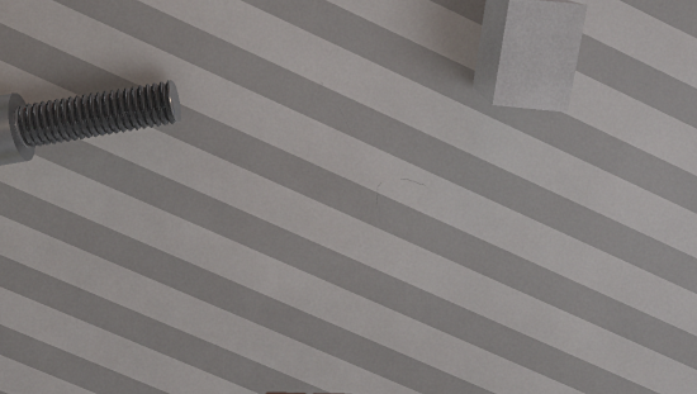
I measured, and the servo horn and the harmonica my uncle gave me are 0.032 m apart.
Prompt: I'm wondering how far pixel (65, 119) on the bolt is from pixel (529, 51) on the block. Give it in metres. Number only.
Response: 0.159

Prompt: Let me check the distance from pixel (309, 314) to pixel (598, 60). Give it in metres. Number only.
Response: 0.145

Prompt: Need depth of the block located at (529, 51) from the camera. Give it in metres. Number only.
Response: 0.295

